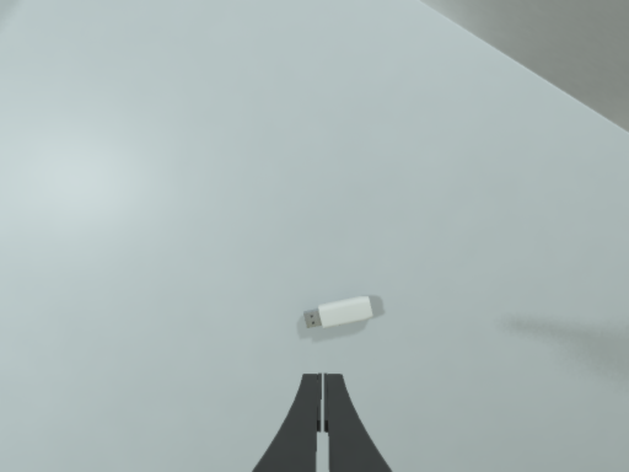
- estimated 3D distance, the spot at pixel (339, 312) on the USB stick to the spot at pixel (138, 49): 23 centimeters
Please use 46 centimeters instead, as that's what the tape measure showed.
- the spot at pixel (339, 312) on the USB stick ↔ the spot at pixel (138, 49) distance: 46 centimeters
